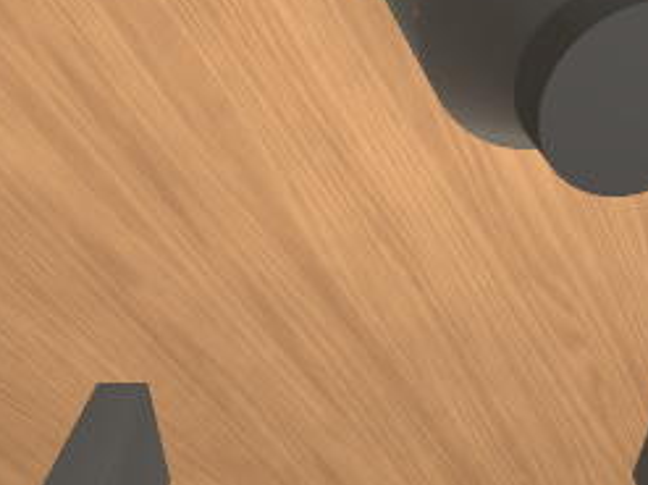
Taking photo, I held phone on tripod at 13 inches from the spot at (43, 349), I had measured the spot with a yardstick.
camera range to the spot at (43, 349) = 13 inches.
